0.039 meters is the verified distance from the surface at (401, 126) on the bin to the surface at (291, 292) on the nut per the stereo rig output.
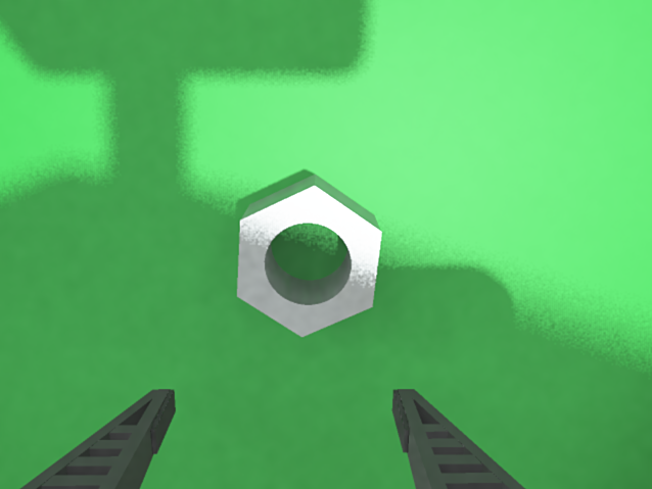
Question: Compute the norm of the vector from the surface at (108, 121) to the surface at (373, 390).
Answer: around 0.08 meters

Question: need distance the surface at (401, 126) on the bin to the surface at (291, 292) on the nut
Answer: 0.039 meters

